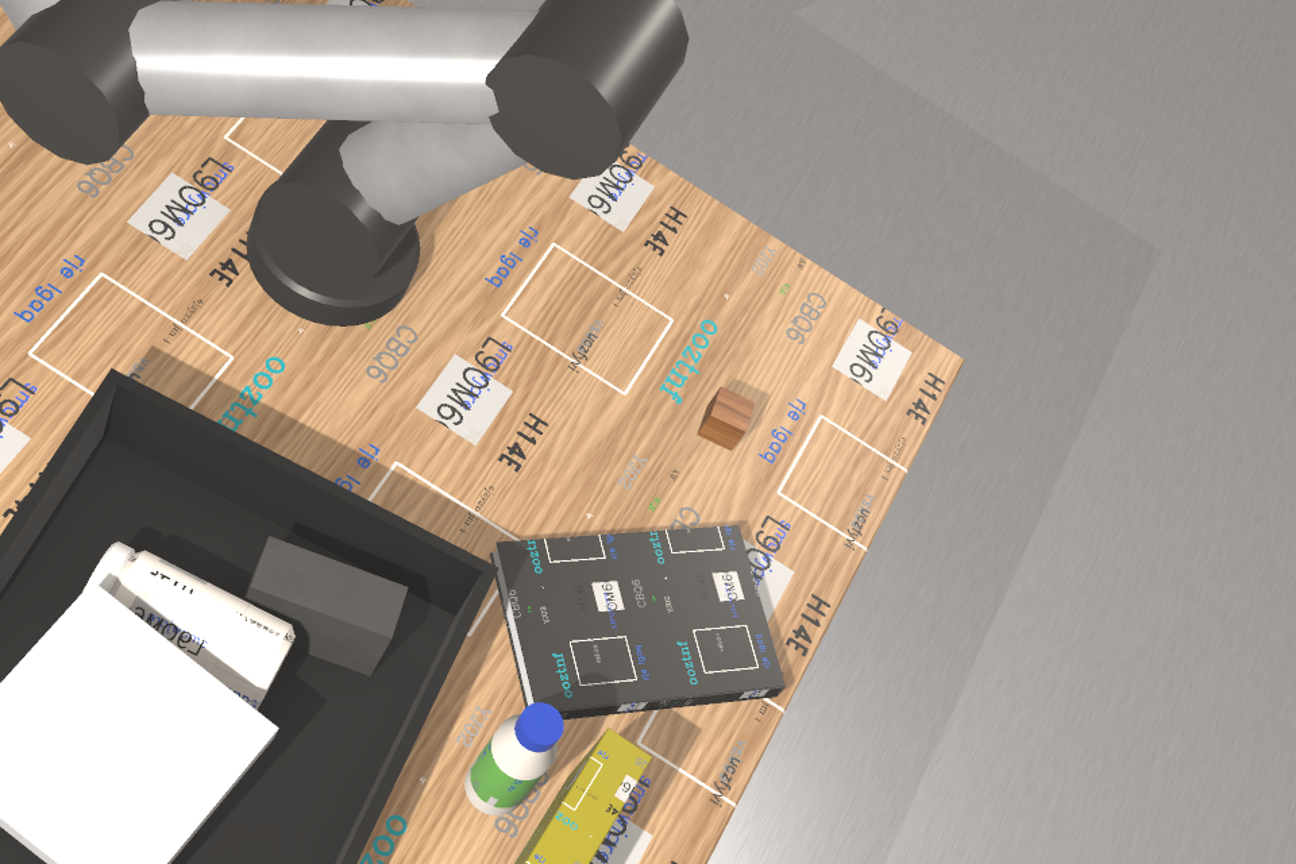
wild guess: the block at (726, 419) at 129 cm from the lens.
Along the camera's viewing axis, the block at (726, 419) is 171 cm out.
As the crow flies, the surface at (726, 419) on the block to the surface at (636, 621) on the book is 20 cm.
